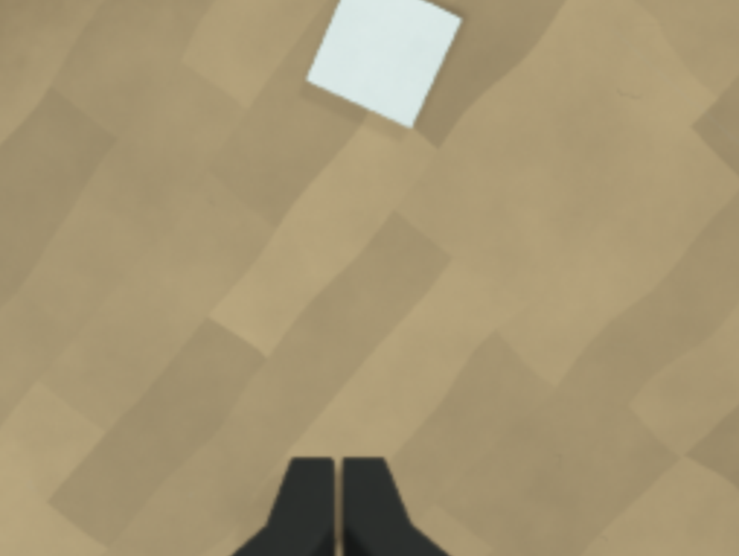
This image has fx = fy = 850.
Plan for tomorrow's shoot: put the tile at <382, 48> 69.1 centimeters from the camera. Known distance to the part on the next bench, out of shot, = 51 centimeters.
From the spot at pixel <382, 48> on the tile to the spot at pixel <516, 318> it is 13.6 centimeters.
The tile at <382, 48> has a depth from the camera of 35.5 centimeters.
